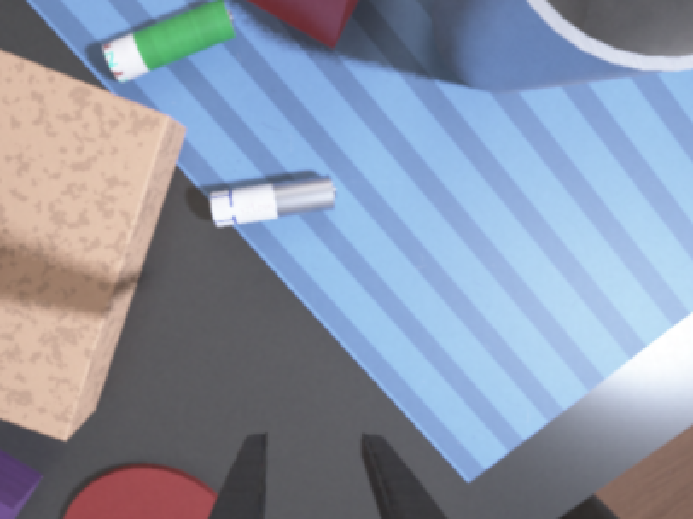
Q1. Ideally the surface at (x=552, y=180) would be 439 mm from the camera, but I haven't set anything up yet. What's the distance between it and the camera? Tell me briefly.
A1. 205 mm.

